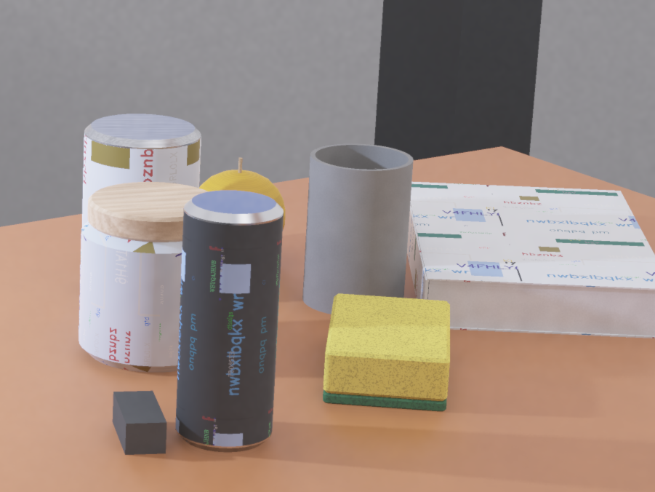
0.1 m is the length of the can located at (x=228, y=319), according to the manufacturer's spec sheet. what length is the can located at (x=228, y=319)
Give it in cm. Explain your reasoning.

Actual size = 10.0 cm, as given
There's nothing to calculate: the length is 10.0 cm.
